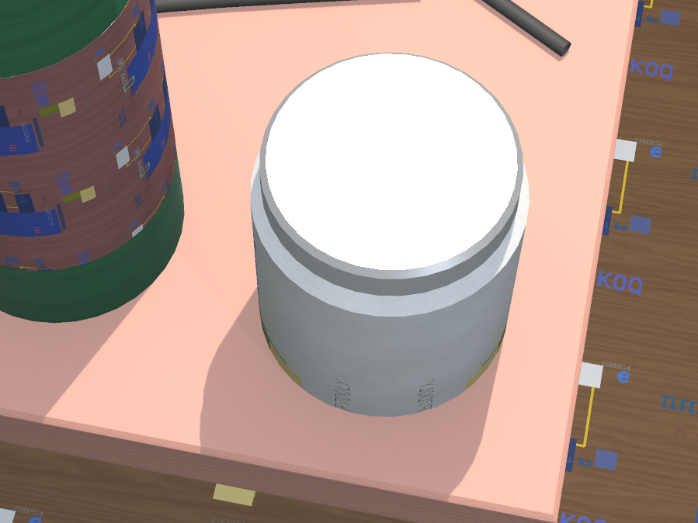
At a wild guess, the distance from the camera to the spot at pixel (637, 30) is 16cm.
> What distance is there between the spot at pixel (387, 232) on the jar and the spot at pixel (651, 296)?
About 90.9cm
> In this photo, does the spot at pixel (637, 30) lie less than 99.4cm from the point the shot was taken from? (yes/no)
No
